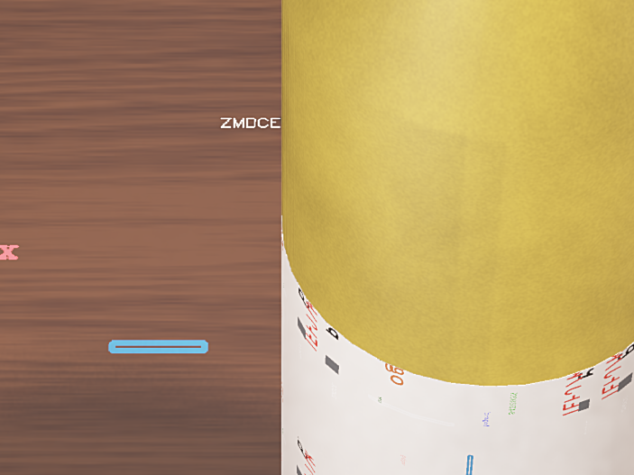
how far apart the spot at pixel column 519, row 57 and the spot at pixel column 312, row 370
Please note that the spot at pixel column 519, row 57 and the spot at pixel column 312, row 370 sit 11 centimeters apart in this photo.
11 centimeters.
